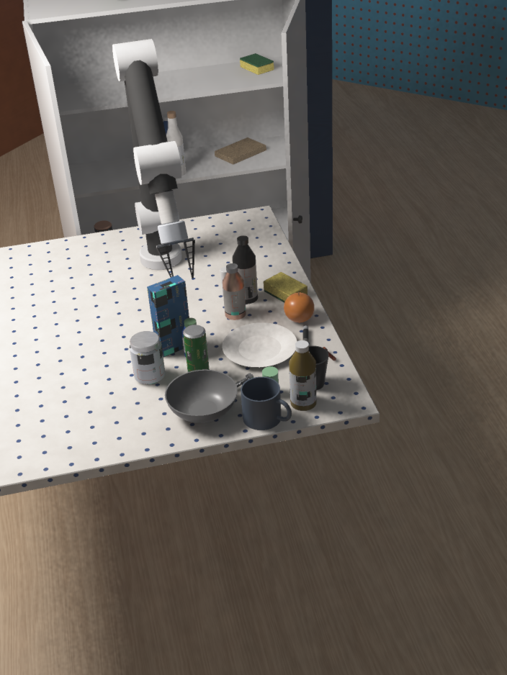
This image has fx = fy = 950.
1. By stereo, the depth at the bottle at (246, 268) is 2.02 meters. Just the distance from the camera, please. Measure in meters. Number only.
2.02
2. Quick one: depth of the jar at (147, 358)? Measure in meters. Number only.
1.82
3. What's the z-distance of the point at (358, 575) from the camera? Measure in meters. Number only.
2.18
